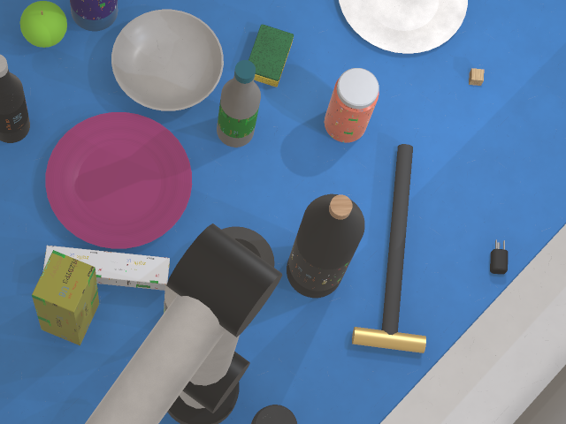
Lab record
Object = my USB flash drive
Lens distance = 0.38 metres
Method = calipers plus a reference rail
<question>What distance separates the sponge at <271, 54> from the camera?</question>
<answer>2.24 metres</answer>
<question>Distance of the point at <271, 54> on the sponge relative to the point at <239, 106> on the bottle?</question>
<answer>0.2 metres</answer>
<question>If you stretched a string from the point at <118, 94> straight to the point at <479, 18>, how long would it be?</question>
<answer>0.62 metres</answer>
